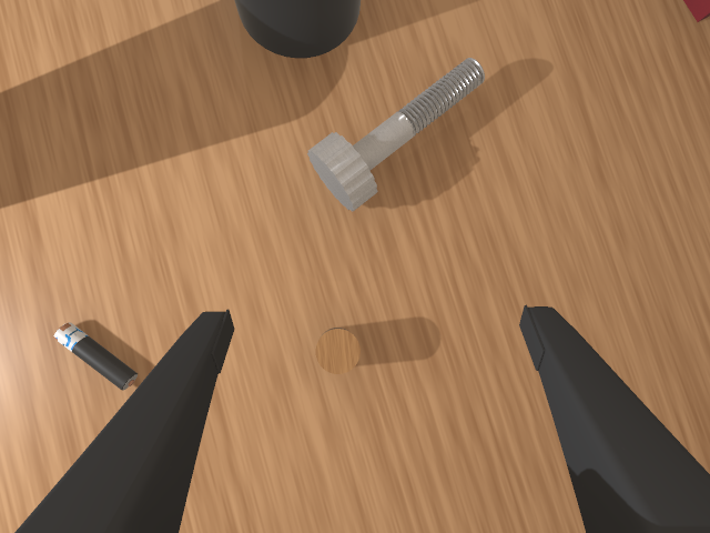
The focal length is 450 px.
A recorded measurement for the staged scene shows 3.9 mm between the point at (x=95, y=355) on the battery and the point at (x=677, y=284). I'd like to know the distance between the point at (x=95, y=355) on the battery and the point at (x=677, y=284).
About 316 mm, going by the photo. Is 3.9 mm a typo?
